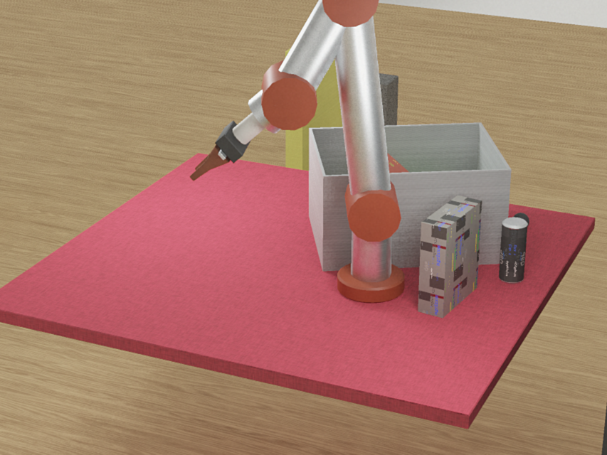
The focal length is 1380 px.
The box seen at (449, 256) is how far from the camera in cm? 272 cm
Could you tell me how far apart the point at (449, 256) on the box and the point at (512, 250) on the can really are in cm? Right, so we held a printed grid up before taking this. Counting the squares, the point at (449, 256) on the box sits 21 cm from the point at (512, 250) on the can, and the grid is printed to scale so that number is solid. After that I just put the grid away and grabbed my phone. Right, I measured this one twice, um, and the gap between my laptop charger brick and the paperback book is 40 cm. 21 cm
